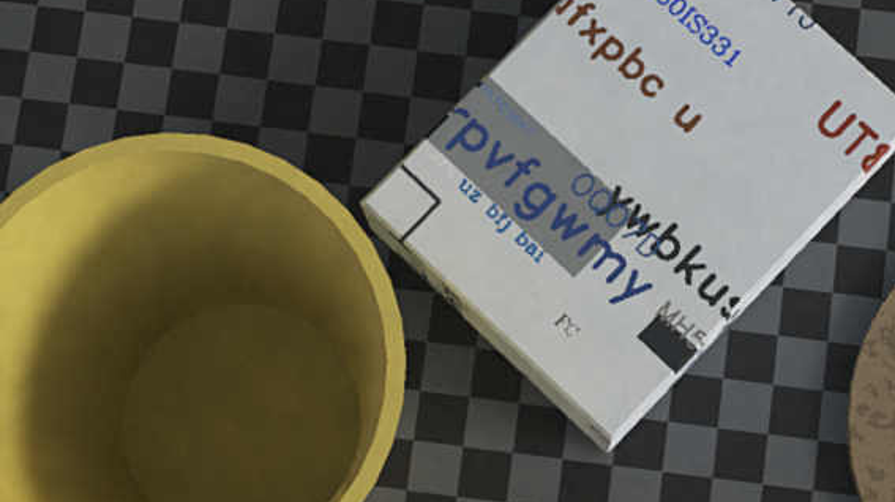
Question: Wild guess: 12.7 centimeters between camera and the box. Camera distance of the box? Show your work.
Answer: Physical span: about 8.9 cm
Endpoints: (480, 331), (793, 3)
Span in pixels = sqrt((793 - 480)^2 + (331 - 3)^2) = 453 px
Focal length: about 2110 px
Distance = focal length * physical span / span in pixels = 2110 * 8.9 / 453 = 41.5 cm
